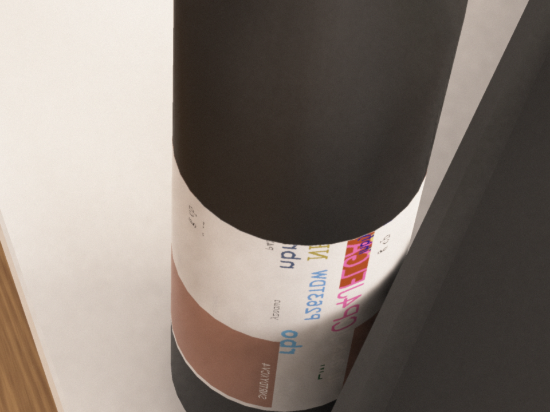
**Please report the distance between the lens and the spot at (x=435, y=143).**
69 cm.

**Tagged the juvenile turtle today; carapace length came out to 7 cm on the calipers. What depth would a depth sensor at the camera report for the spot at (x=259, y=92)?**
41 cm.

